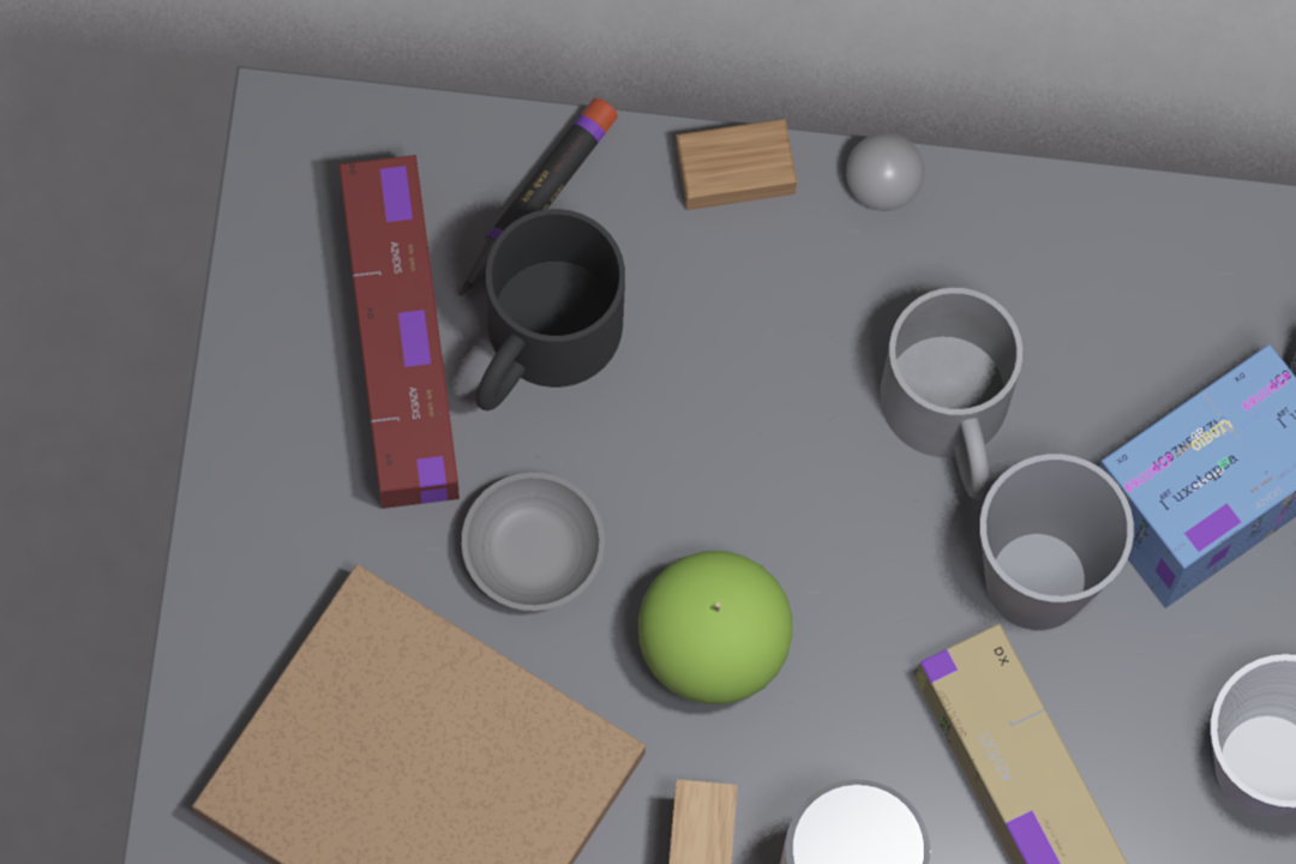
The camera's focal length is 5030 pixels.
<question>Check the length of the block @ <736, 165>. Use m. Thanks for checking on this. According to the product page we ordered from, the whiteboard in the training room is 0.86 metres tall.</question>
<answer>0.06</answer>
